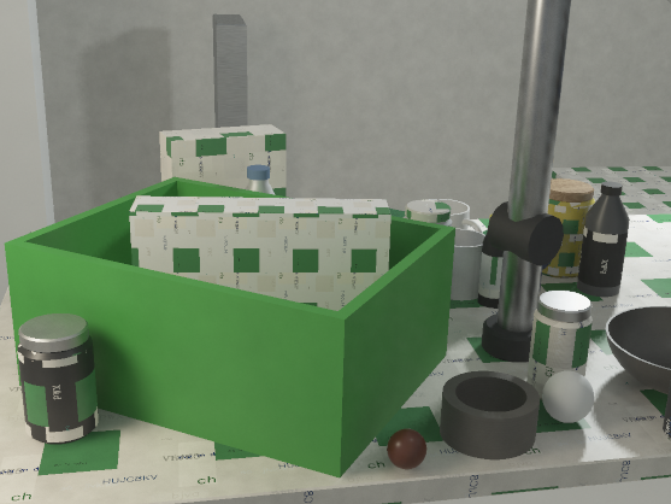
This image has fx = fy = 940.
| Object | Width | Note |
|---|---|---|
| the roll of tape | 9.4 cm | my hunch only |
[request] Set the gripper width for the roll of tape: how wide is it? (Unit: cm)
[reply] 9.9
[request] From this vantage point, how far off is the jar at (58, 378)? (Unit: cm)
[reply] 91.4
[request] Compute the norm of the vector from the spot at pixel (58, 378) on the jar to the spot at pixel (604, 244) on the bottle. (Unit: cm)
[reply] 77.6
